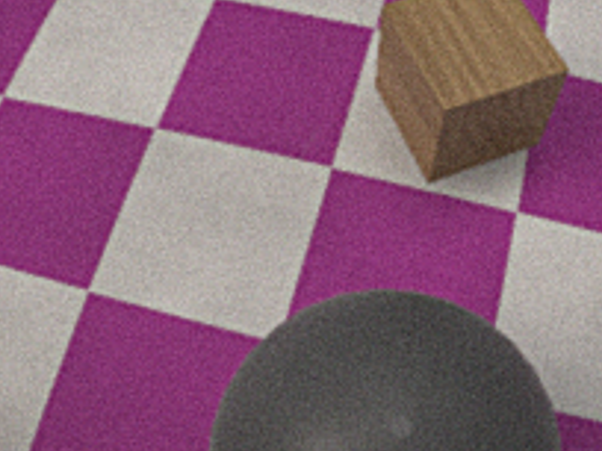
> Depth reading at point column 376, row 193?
0.214 m
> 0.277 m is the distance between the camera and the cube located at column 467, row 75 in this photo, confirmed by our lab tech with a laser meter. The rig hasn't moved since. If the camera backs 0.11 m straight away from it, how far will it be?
0.387 m
